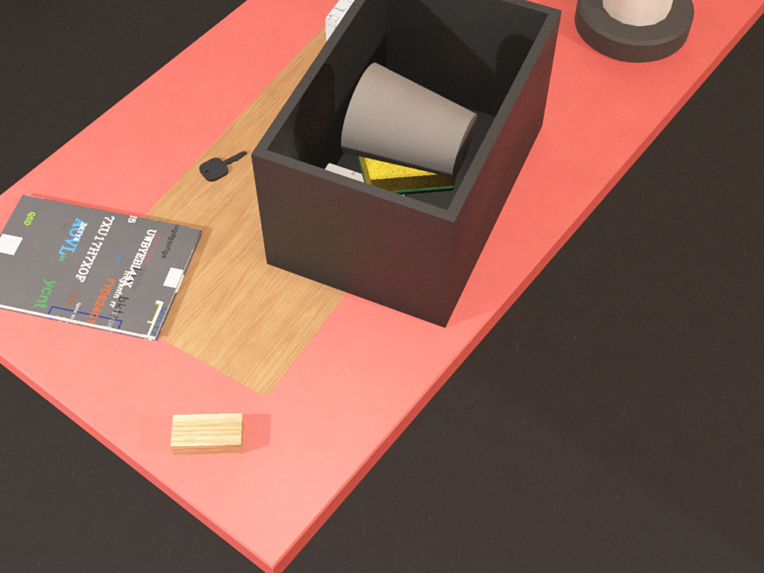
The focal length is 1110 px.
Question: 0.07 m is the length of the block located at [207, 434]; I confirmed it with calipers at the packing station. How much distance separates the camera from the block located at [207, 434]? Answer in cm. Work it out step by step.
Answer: True size ≈ 7.0 cm (your figure)
Endpoints: (171, 435), (243, 433)
Size in pixels = √((243 − 171)² + (435 − 433)²) = 72 px
Depth = focal length × true size / size in pixels = 1110 × 7.0 / 72 = 107.9 cm
